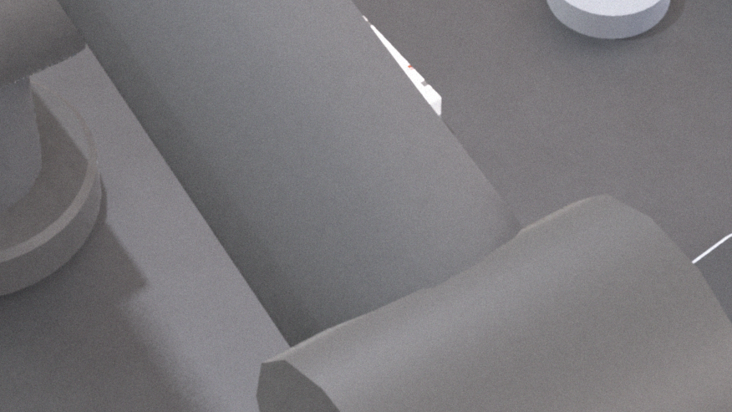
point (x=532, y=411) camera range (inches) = 27.4
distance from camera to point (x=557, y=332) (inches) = 27.9
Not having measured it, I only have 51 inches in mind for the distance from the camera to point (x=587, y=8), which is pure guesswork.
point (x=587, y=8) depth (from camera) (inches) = 55.9
